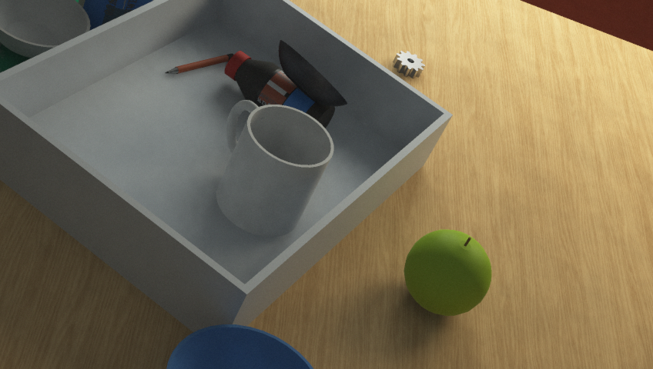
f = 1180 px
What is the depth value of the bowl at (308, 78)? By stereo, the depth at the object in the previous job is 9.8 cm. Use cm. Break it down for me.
Real size ≈ 7.8 cm
Opposite edges: (279, 50), (334, 105)
Apparent size = √((334 − 279)² + (105 − 50)²) = 78 px
Depth = focal length × real size ÷ apparent size = 1180 × 7.8 ÷ 78 = 118.0 cm
